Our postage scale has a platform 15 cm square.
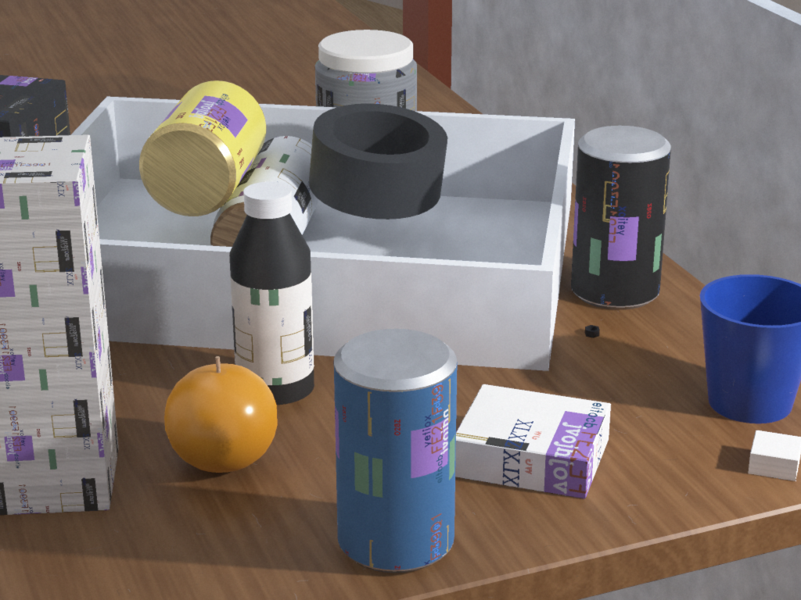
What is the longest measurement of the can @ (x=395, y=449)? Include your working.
Distance ~ 88.2 cm
Edges: (395, 329), (395, 572)
Apparent span = 572 - 329 = 243 px
Focal length ~ 1610 px
True span = distance * apparent span / focal length = 88.2 * 243 / 1610 = 13.3 cm
